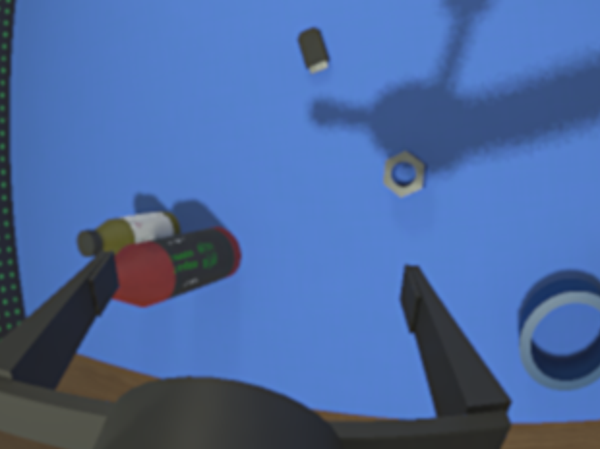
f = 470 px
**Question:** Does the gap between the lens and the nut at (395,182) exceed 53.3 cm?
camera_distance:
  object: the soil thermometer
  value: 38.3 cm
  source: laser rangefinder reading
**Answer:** no

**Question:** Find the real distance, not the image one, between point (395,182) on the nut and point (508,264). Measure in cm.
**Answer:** 13.6 cm

